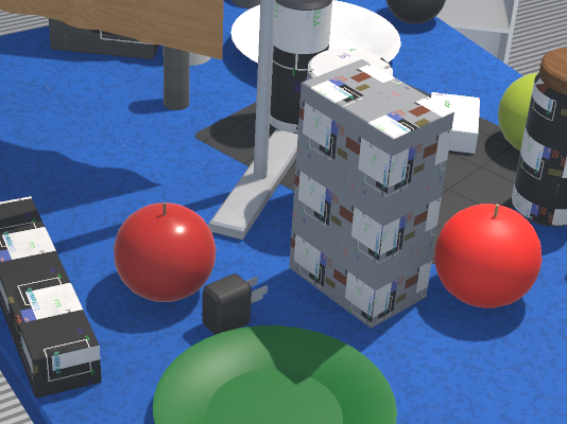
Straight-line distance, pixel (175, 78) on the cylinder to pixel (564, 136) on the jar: 37.2 cm.
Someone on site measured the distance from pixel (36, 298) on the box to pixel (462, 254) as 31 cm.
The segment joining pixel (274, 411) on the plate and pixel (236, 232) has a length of 20.3 cm.
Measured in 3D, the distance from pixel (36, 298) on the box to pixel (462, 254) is 31 cm.
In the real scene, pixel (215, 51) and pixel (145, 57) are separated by 23.7 cm, point to point.
